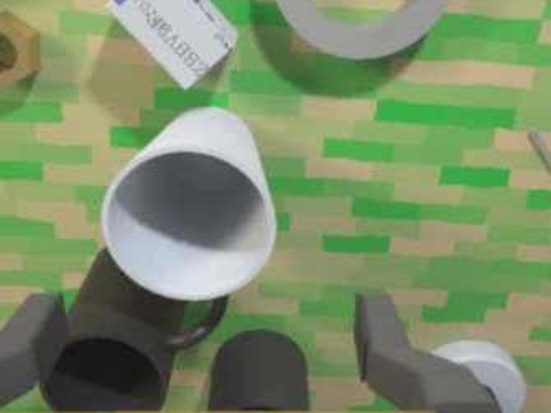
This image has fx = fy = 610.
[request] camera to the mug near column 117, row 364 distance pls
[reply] 42.4 cm
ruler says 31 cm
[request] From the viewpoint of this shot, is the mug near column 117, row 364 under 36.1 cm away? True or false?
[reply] True
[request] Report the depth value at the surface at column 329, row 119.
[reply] 29.8 cm
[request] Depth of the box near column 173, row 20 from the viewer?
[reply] 24.5 cm
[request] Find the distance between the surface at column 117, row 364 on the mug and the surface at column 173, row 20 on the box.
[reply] 17 cm
